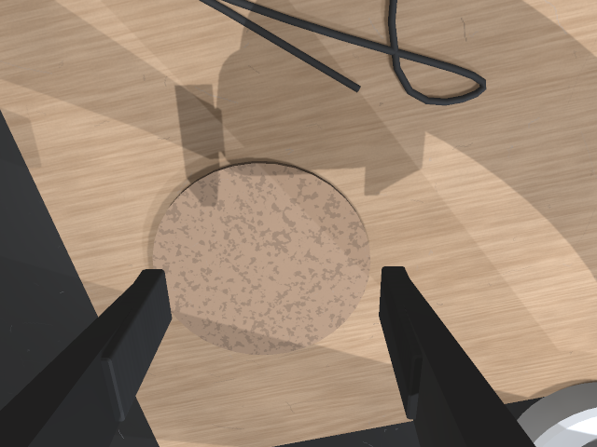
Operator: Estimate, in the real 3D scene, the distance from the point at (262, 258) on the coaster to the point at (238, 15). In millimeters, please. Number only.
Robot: 106
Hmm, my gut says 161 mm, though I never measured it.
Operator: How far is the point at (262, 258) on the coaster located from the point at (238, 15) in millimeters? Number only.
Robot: 106
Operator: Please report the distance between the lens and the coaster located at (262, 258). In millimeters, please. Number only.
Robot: 209
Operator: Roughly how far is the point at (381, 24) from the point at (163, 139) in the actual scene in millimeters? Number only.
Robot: 102
